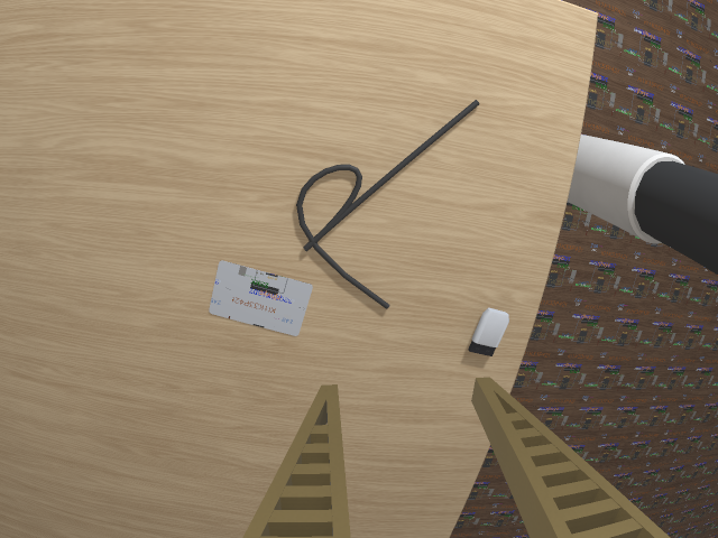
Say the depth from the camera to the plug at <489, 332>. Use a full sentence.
The camera is separated from the plug at <489, 332> by 0.433 m.

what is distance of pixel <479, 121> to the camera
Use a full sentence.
The distance from the camera to pixel <479, 121> is 0.375 m.

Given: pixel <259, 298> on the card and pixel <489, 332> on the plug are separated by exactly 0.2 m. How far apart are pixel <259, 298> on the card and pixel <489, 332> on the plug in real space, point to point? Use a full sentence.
The distance from pixel <259, 298> on the card to pixel <489, 332> on the plug is 0.2 m.

